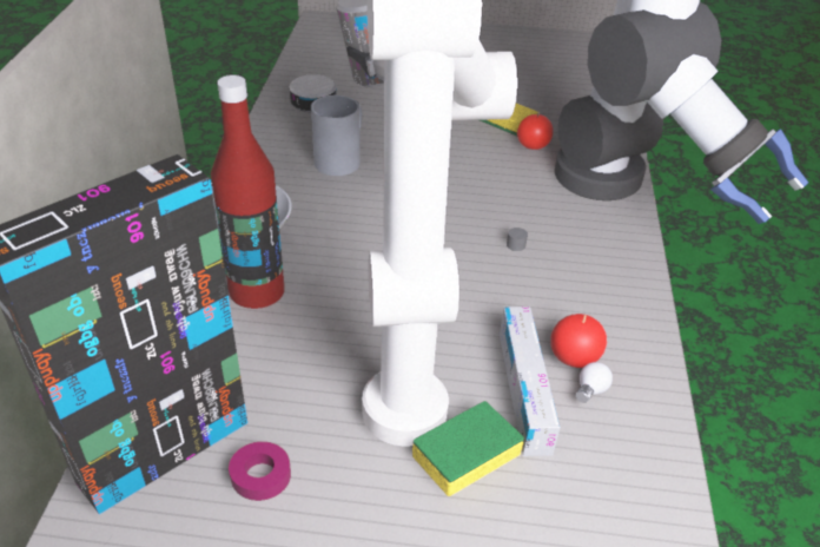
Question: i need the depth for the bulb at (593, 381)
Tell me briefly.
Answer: Estimated at 94.7 centimeters.

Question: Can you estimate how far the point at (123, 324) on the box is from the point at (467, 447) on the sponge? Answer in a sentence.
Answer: That's roughly 38.1 centimeters.

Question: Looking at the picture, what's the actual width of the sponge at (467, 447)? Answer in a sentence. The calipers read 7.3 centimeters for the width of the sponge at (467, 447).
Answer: It's 7.3 centimeters.

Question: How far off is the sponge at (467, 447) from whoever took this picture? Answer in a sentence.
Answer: That's 87.2 centimeters.

